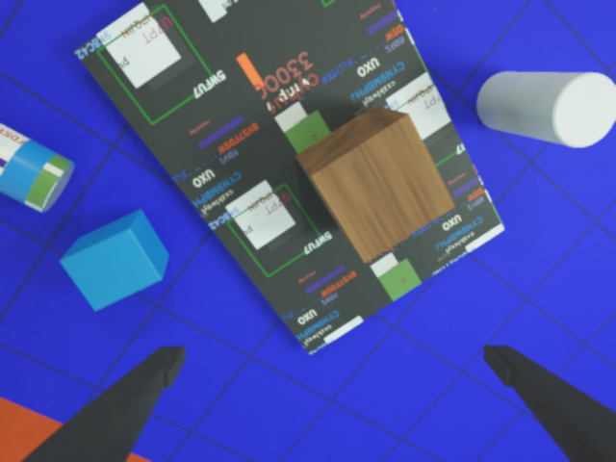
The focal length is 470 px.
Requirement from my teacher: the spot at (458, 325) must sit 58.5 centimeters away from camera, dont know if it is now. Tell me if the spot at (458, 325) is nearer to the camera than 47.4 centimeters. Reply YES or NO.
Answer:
YES
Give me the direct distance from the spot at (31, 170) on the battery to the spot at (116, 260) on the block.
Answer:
Approximately 5 centimeters
